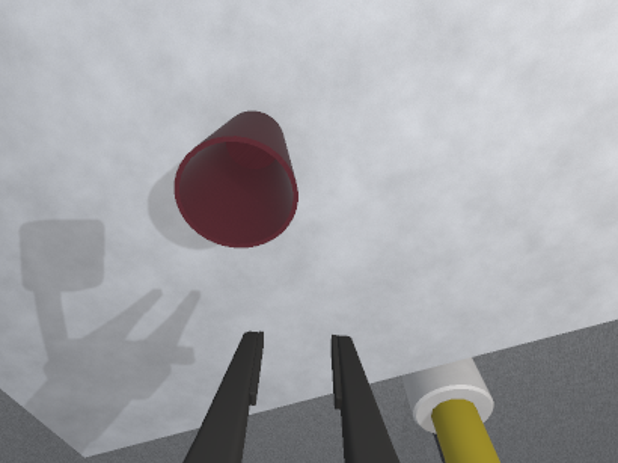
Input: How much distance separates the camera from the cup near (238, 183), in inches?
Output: Approx. 10.9 inches
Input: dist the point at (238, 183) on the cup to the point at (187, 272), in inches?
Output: Approx. 5 inches
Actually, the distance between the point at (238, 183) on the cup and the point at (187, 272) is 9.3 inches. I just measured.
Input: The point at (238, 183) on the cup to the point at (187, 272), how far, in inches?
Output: 9.3 inches
